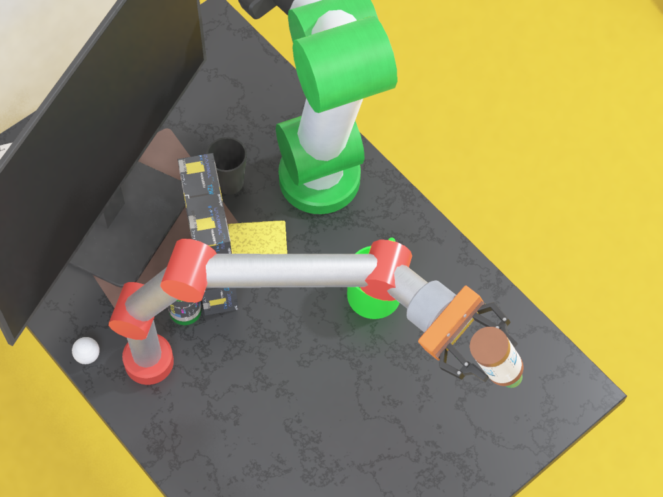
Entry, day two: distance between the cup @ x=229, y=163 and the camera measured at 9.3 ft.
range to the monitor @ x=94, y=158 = 8.3 ft
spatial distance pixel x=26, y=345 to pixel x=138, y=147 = 4.5 ft
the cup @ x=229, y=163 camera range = 9.3 ft
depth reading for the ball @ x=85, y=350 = 8.6 ft
